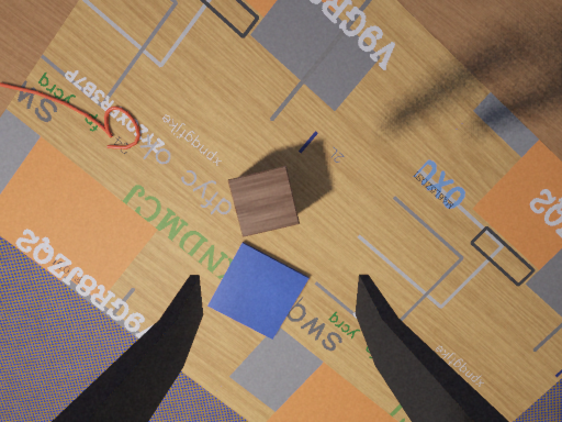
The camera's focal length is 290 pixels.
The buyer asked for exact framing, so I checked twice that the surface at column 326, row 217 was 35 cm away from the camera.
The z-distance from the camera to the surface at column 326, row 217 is 35 cm.
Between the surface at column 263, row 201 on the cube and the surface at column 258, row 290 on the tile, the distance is 13 cm.
